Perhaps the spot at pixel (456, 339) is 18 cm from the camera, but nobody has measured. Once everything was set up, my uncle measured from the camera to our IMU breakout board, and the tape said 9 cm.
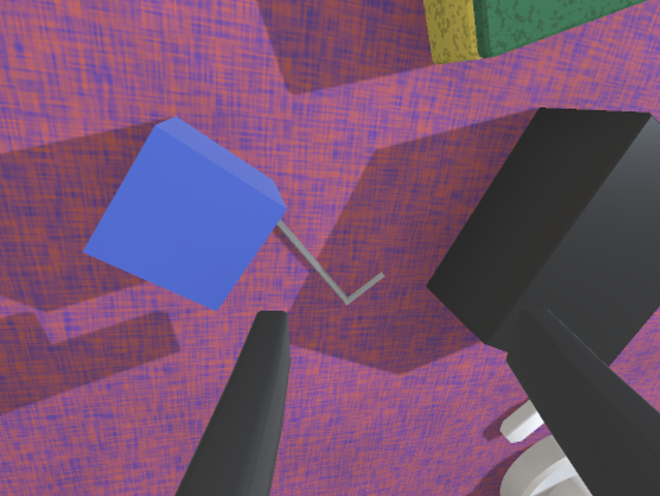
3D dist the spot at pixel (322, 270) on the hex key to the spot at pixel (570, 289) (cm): 10
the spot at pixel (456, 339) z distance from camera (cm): 21
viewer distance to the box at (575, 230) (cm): 13
